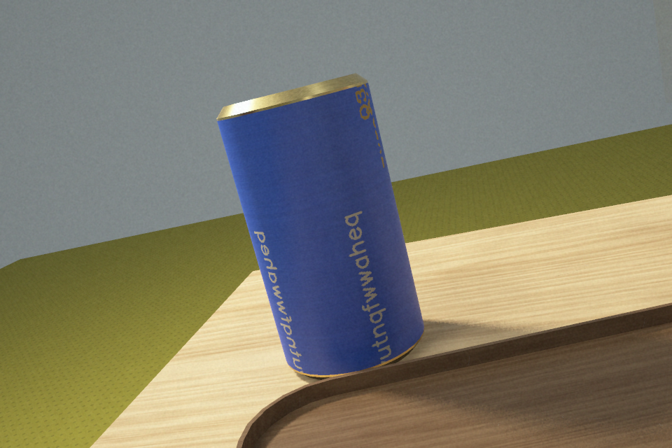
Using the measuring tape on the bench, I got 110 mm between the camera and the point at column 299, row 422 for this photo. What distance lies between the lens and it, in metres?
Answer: 0.11 metres.
